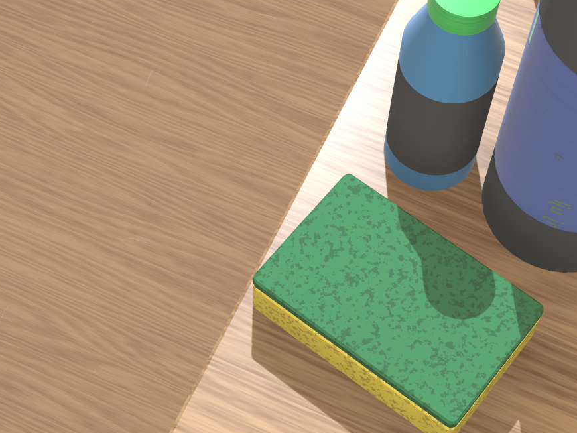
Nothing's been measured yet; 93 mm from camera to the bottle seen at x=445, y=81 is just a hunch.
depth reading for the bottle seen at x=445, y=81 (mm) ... 601
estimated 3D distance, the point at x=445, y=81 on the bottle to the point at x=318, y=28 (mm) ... 1276
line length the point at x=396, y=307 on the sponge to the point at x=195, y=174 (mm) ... 1144
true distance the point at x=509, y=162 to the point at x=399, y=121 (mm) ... 58
